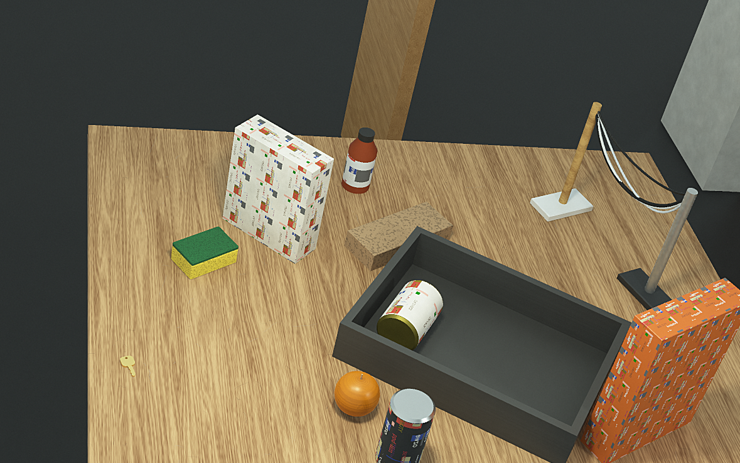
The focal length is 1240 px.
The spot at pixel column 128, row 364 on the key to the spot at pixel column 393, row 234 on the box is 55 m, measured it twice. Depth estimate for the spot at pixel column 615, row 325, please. About 206 centimetres from the camera.
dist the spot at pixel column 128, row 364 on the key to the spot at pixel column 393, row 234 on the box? I think there's been a mix-up: it looks like 55 centimetres, not 55 m.
